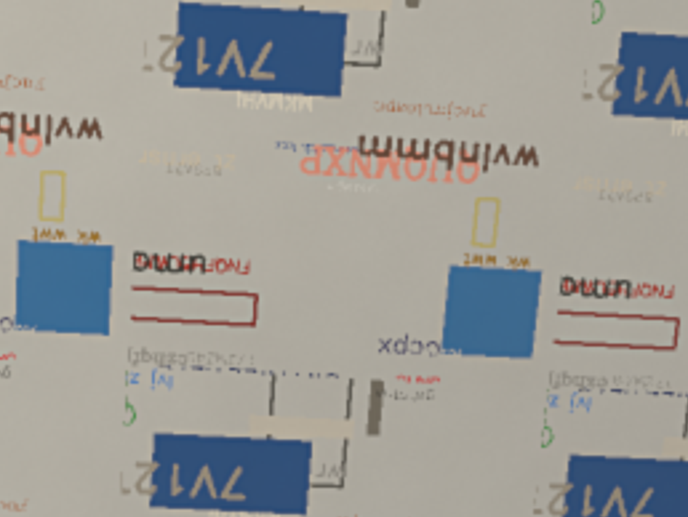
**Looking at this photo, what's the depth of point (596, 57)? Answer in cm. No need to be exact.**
approx. 22 centimetres

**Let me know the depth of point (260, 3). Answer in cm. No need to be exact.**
approx. 21 centimetres

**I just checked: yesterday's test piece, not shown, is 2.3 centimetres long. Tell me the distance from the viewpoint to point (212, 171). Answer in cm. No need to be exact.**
approx. 21 centimetres

